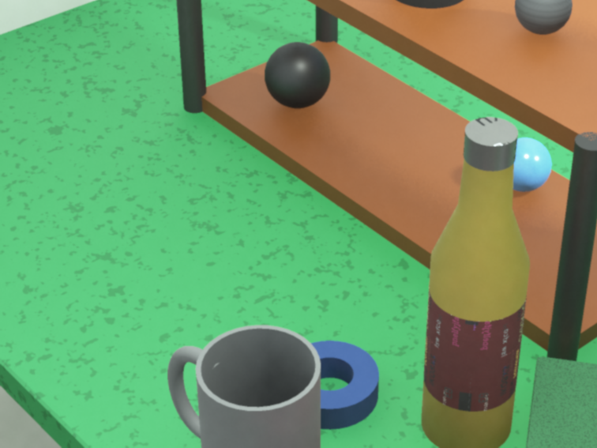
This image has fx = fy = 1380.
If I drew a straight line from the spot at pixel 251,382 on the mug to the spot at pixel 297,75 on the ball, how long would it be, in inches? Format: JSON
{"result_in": 14.7}

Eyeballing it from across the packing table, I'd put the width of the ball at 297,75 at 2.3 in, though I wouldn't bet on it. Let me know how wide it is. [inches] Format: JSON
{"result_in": 2.2}

